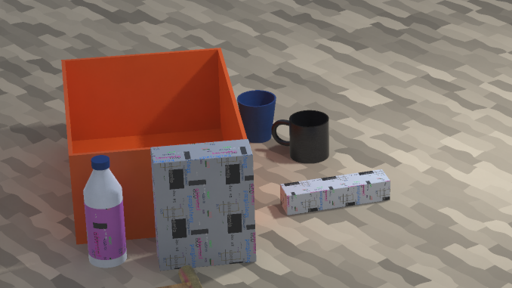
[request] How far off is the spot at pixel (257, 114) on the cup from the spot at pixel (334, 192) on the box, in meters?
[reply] 0.29 metres
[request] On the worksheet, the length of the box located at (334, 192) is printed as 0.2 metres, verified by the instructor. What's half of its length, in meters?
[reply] It works out to 0.1 metres.
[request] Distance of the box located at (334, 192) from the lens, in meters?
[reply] It's 3.02 metres away.
